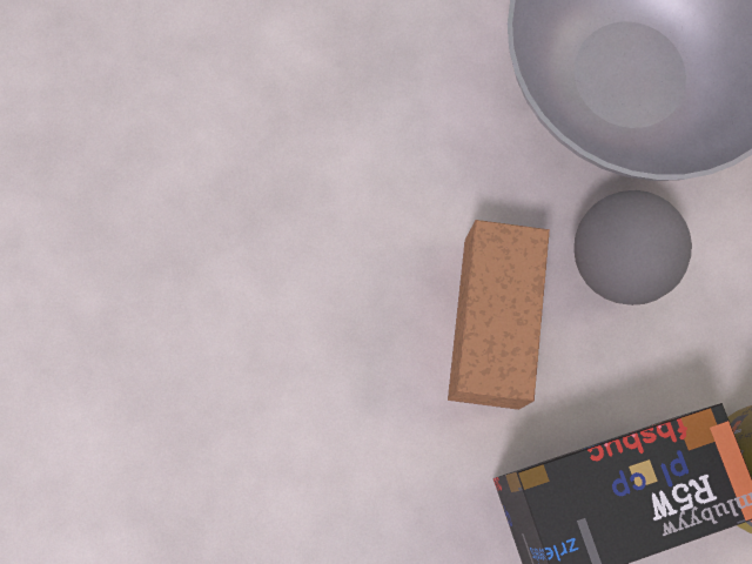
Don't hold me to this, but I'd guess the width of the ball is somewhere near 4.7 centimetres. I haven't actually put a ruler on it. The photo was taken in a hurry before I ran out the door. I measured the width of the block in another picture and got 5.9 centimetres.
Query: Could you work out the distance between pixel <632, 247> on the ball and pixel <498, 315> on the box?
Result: 8.3 centimetres.
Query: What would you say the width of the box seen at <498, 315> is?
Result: 4.8 centimetres.
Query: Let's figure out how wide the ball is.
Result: 6.4 centimetres.
